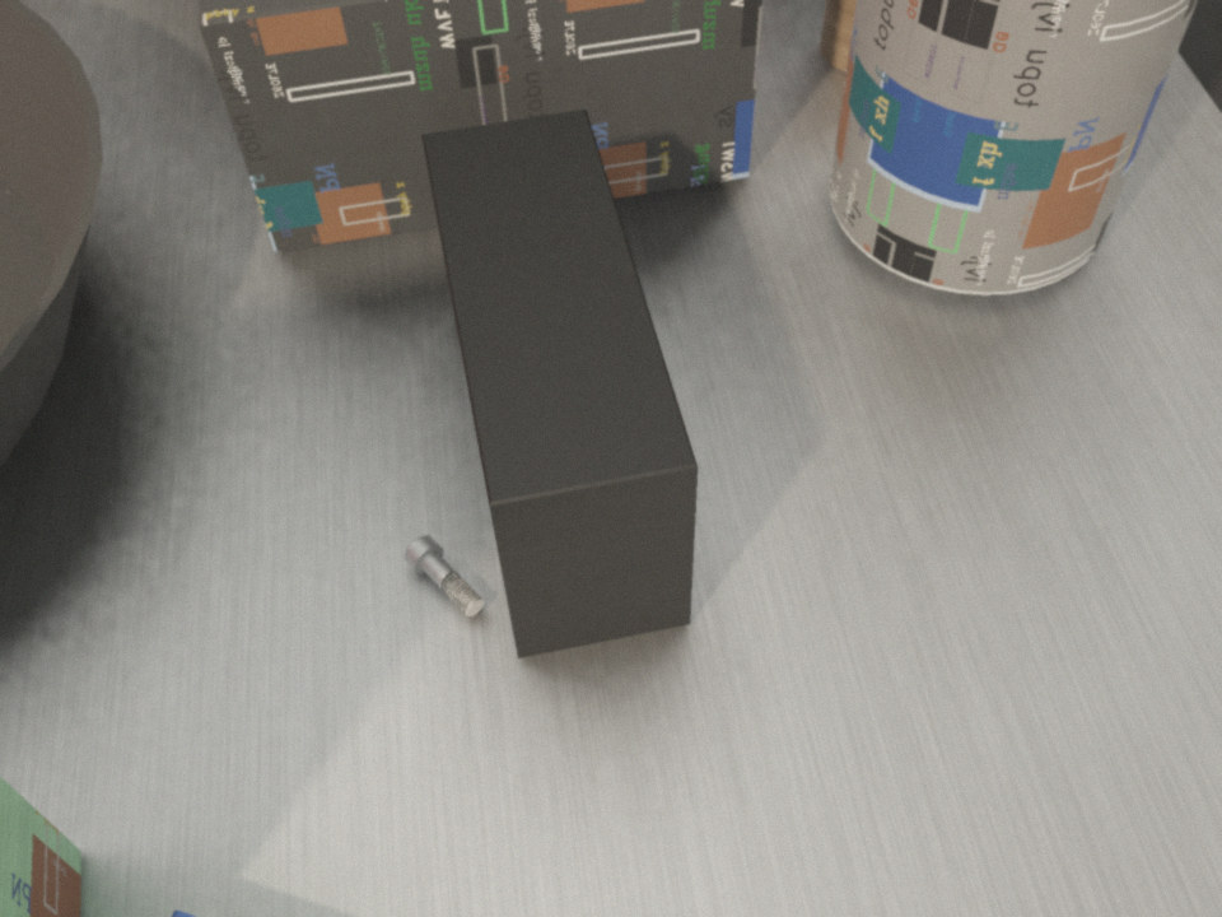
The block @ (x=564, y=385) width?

3.7cm

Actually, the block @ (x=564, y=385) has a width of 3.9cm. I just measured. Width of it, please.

3.9cm

